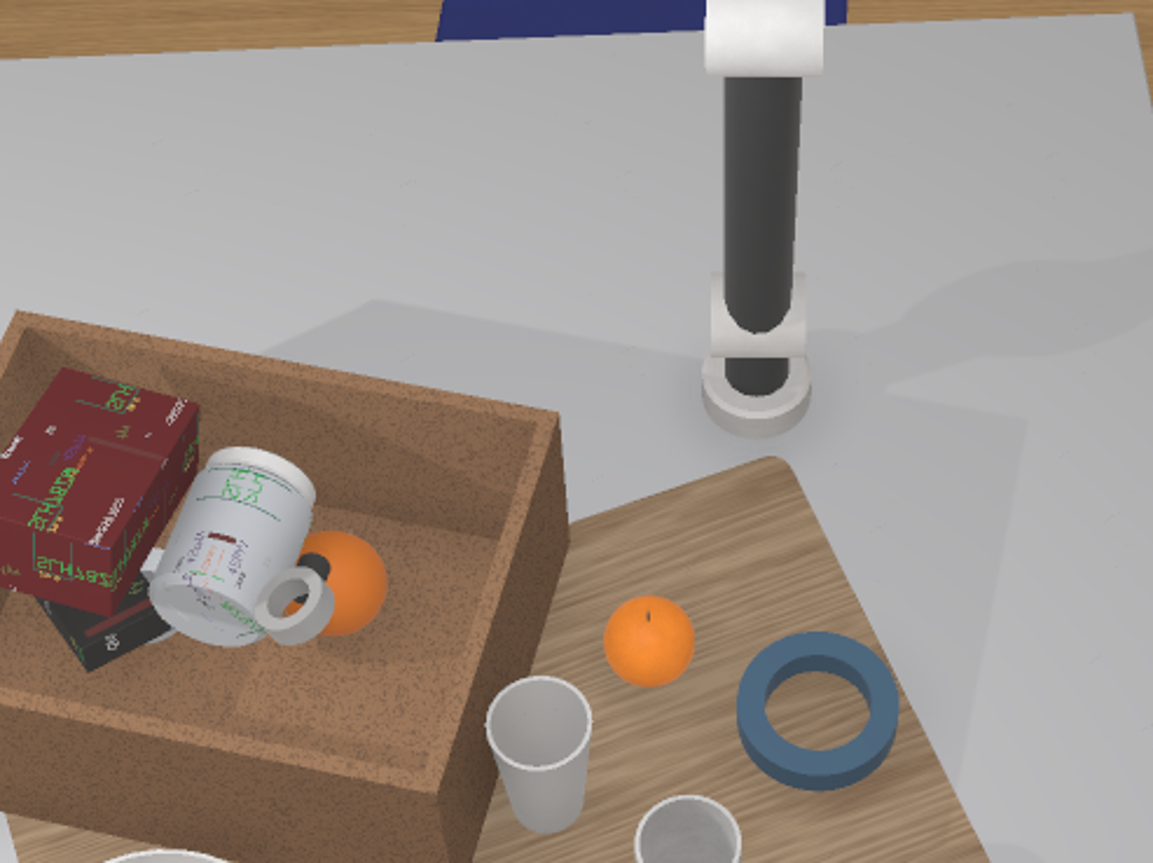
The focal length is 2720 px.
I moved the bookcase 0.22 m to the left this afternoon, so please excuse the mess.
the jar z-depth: 1.85 m
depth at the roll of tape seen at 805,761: 1.89 m
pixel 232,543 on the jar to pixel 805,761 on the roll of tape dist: 0.42 m
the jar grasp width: 0.08 m
